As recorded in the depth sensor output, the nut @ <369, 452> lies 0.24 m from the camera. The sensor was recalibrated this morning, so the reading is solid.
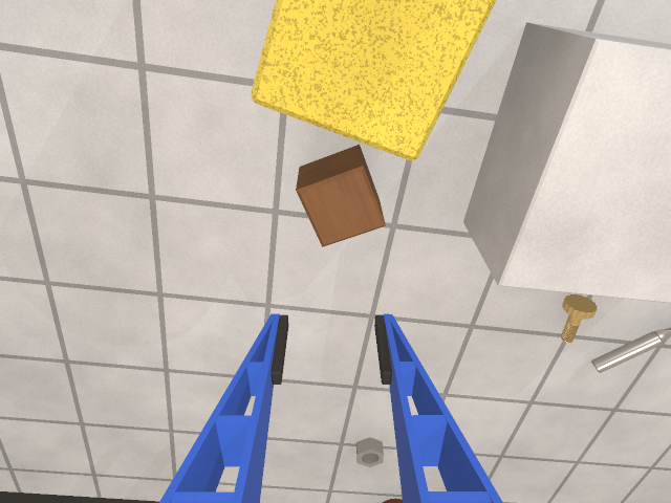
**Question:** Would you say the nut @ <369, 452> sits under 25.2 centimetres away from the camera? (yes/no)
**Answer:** Yes.

